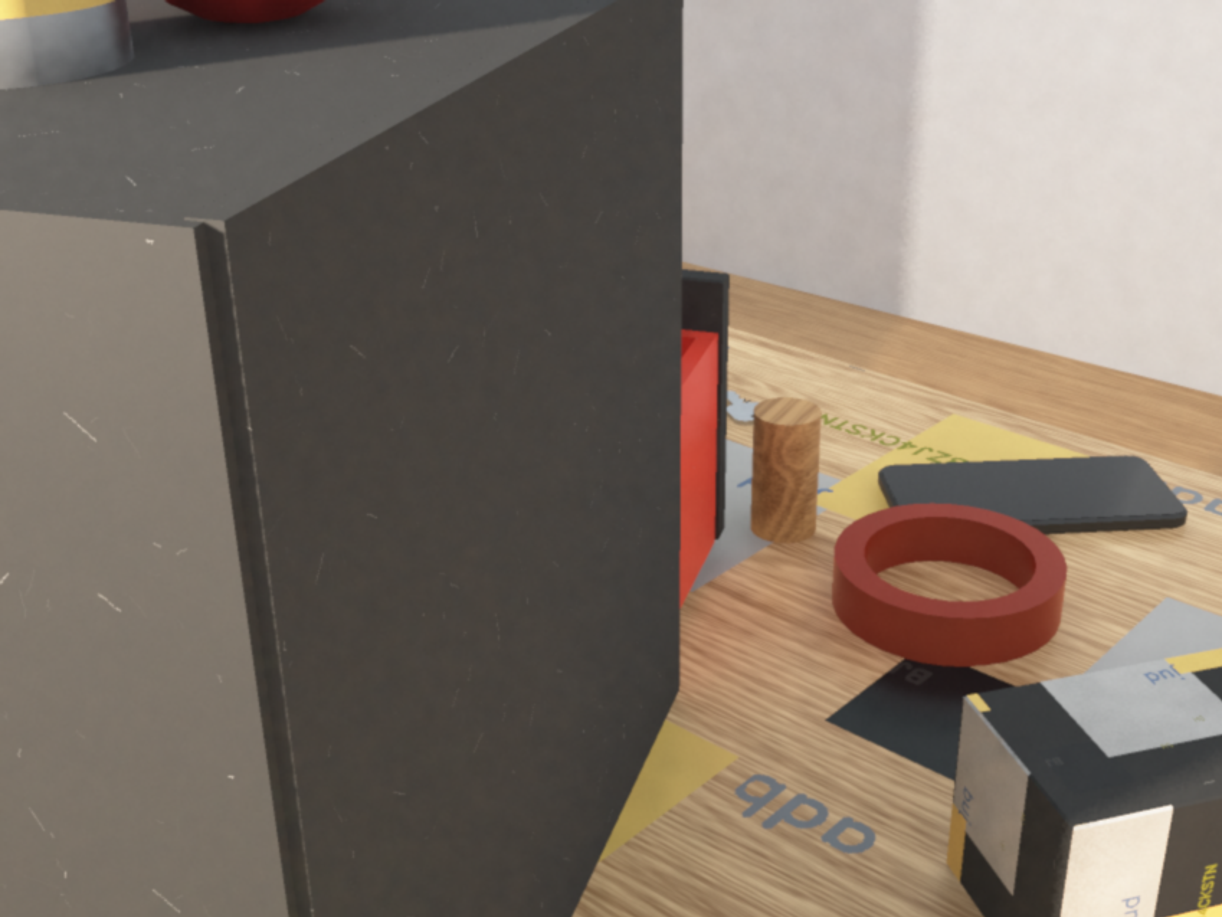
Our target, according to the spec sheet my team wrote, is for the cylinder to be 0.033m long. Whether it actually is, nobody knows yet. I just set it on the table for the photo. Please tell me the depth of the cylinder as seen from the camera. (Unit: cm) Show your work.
True size: about 6.9 cm
Opposite edges: (783, 542), (787, 398)
Apparent size = sqrt((787 - 783)^2 + (542 - 398)^2) = 144 px
Focal length: about 1550 px
Depth = focal length * true size / apparent size = 1550 * 6.9 / 144 = 74.3 cm
